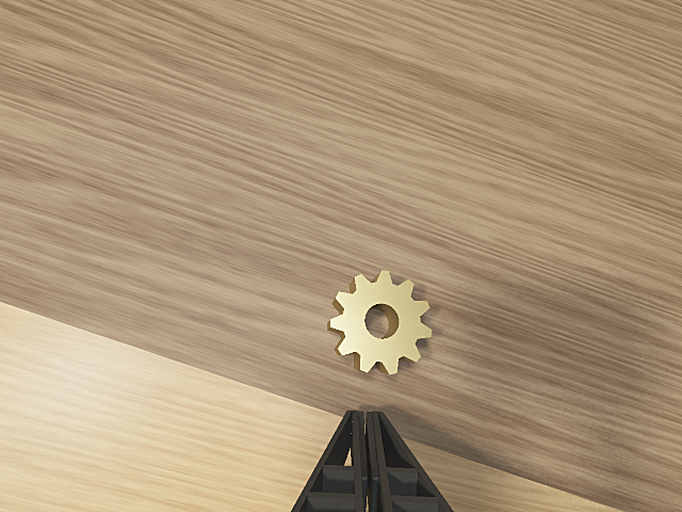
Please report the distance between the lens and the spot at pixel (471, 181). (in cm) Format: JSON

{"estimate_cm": 16}

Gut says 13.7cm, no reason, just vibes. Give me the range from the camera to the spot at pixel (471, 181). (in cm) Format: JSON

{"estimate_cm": 16}

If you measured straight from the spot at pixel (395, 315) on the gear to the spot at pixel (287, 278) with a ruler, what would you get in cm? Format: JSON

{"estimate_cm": 4.1}

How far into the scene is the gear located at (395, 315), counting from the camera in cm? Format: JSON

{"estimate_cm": 13.1}

